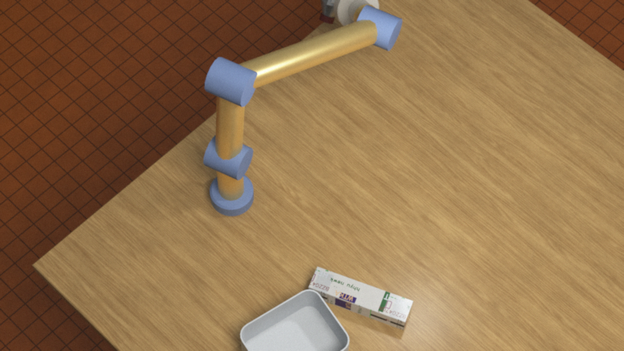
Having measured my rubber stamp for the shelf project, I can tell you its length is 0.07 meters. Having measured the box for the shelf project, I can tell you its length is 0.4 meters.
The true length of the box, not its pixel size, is 0.4 meters.
